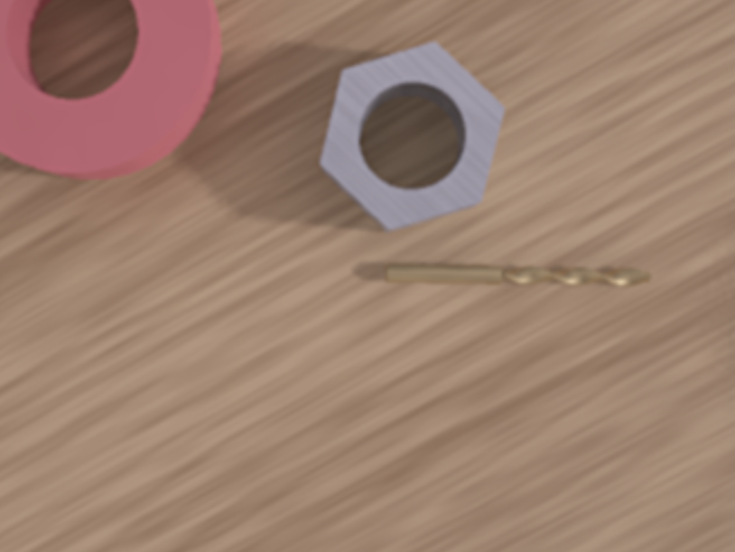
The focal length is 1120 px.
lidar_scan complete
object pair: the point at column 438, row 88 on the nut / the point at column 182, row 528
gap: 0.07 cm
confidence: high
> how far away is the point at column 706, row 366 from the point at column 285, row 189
11.3 cm
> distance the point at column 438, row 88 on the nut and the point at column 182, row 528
It looks closer to 12.7 cm, so I'd double-check that 0.07 cm.
